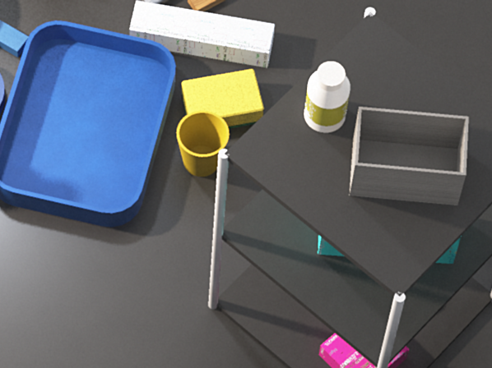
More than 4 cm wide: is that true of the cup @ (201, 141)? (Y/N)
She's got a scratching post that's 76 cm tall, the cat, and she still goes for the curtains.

Y.

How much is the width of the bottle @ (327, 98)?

4 cm.

